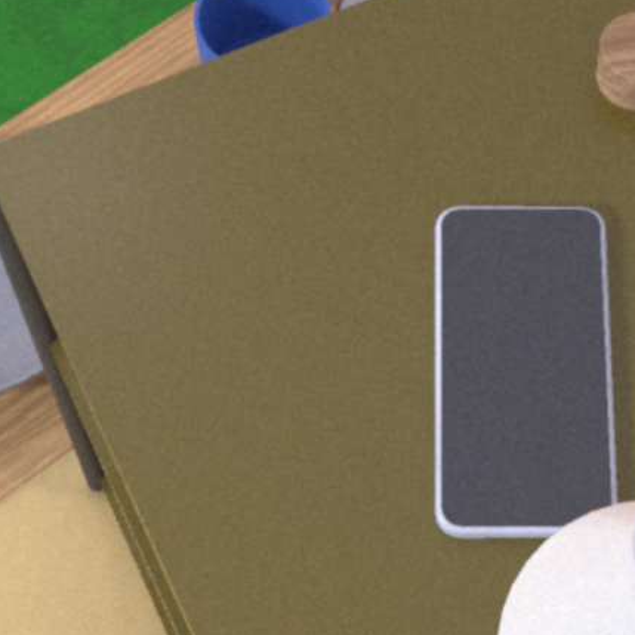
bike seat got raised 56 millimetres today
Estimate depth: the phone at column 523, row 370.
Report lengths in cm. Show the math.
Physical span: about 7.0 cm
Edge pixels: (437, 372), (610, 372)
Span in pixels = 610 - 437 = 173 px
Focal length: about 2080 px
Depth = focal length * physical span / span in pixels = 2080 * 7.0 / 173 = 84.2 cm
